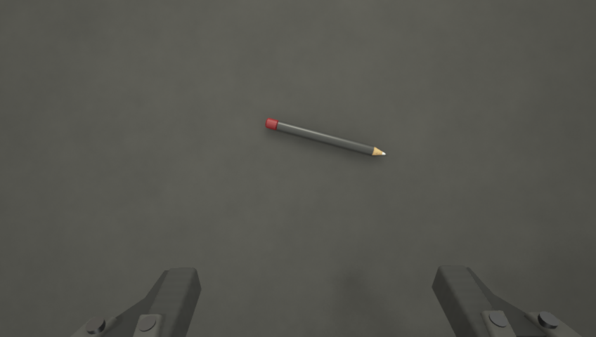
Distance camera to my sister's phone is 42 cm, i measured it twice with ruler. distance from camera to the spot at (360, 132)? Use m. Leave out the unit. 0.224
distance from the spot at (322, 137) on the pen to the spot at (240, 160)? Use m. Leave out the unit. 0.067
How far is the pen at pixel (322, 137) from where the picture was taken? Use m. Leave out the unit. 0.216
